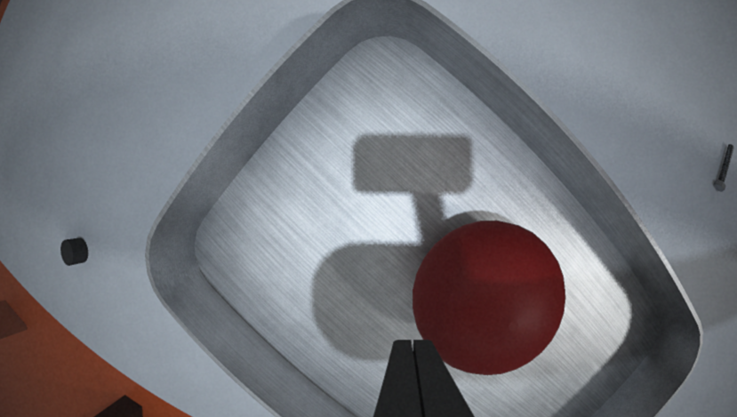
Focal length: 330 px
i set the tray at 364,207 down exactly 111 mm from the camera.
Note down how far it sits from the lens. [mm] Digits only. 111
